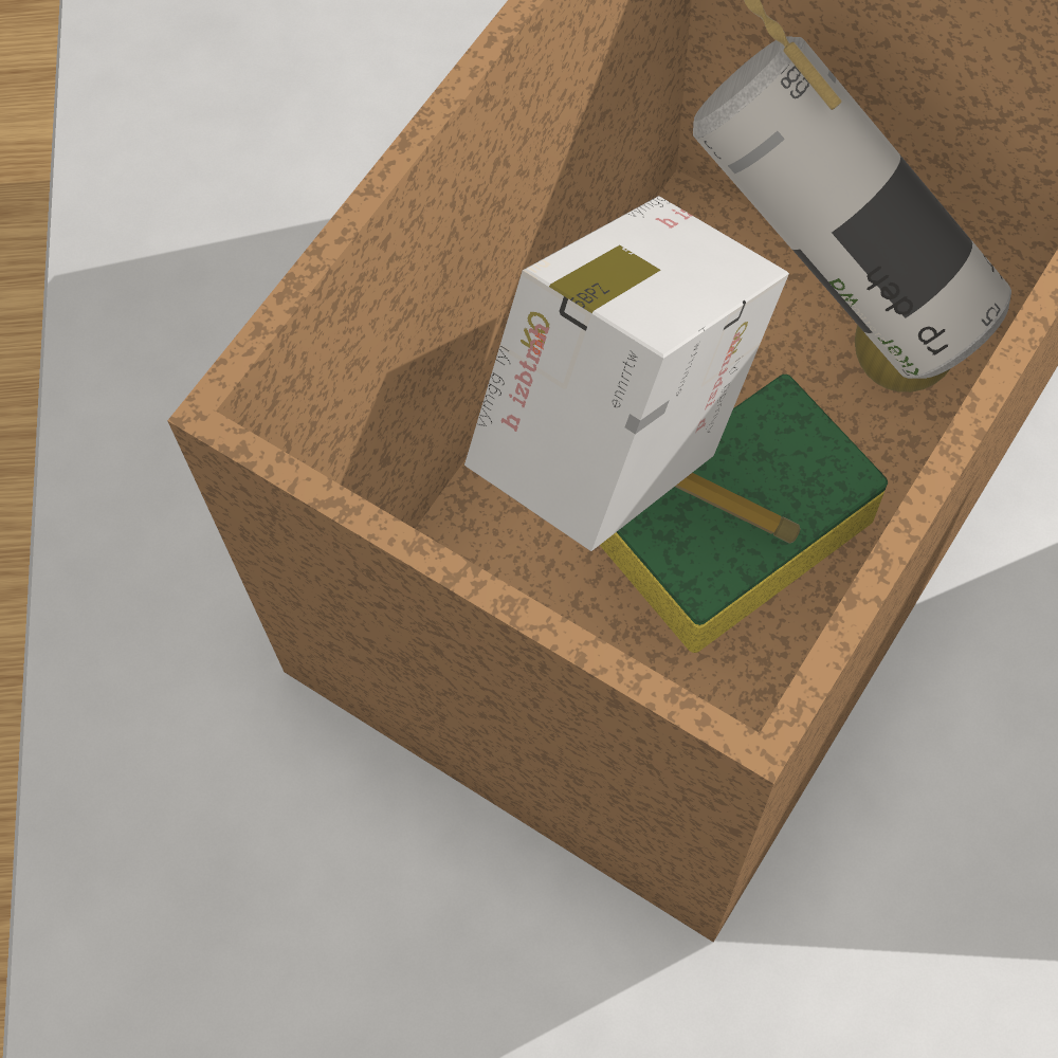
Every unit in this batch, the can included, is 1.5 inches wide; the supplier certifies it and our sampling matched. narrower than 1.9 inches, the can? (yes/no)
yes
